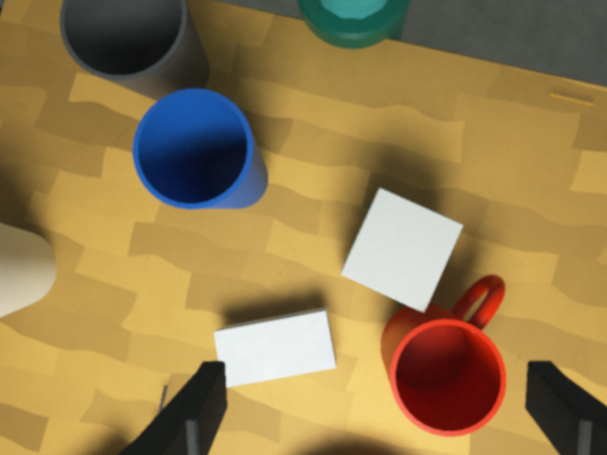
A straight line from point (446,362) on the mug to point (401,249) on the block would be 11 centimetres long.
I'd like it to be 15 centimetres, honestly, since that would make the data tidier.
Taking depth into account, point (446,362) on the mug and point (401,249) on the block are 11 centimetres apart.
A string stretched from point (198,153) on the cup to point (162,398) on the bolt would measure 19 centimetres.
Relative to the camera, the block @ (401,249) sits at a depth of 27 centimetres.
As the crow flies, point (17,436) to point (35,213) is 17 centimetres.
